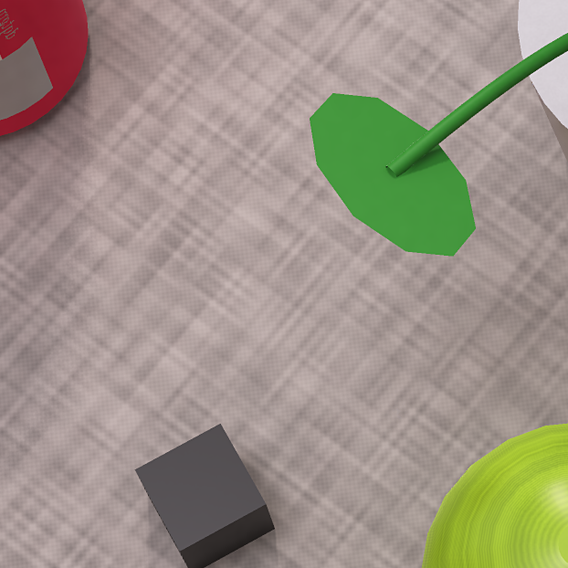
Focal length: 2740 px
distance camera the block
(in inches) 29.2 inches
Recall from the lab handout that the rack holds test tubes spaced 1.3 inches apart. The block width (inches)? 1 inch
